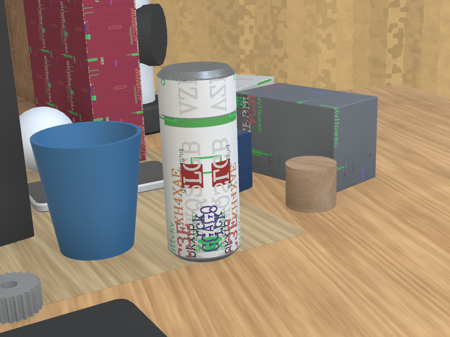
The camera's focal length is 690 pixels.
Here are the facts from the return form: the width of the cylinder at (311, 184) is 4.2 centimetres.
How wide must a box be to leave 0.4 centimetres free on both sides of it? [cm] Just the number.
5
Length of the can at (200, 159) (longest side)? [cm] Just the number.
14
